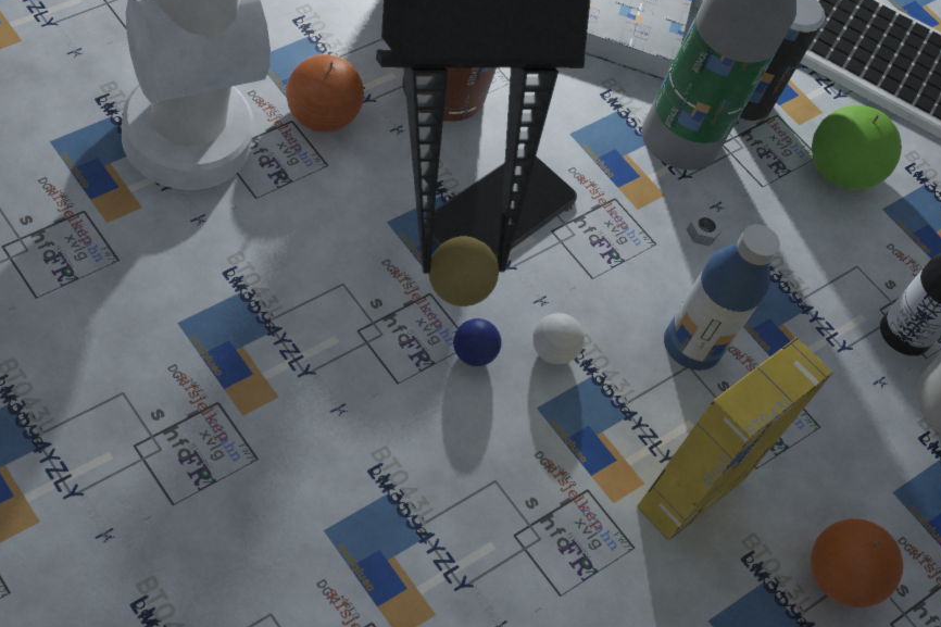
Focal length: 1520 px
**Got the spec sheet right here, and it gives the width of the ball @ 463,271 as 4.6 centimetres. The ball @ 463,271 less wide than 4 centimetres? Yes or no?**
No.

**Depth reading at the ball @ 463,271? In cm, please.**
103.4 centimetres.

